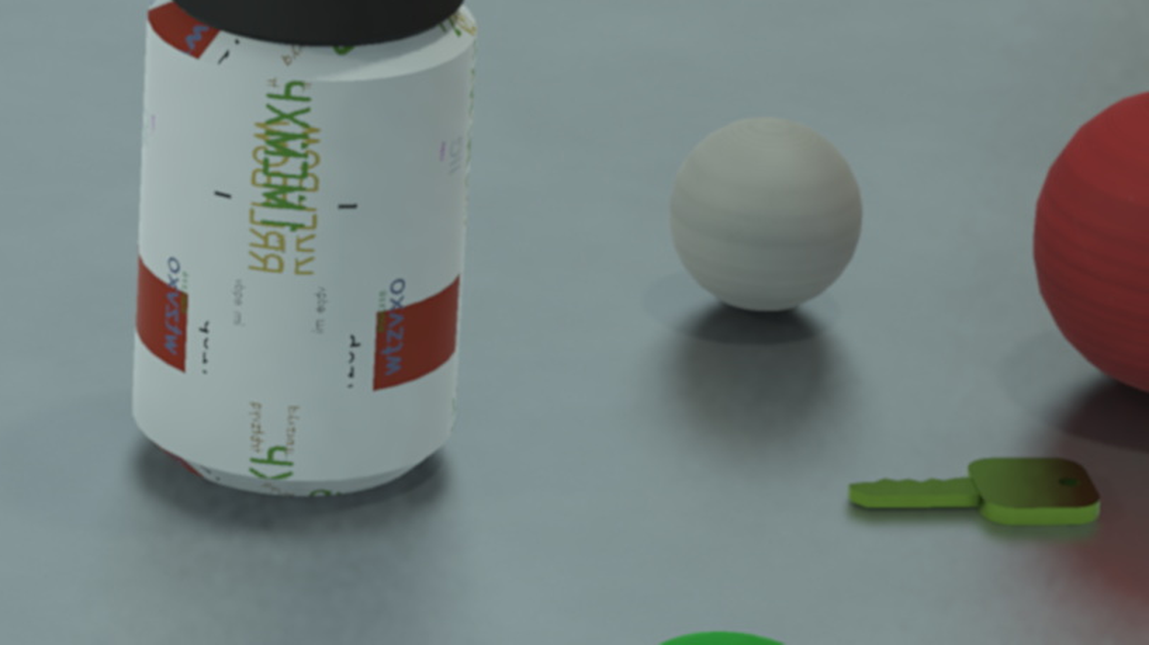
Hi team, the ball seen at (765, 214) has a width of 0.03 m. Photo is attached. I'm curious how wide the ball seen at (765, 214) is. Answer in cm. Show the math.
True span ≈ 3.0 cm (your figure)
Answer: 3.0 cm
